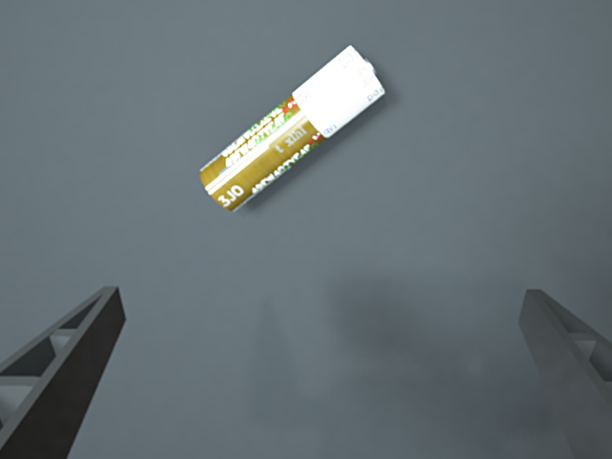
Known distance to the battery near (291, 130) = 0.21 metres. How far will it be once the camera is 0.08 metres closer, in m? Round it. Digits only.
0.13
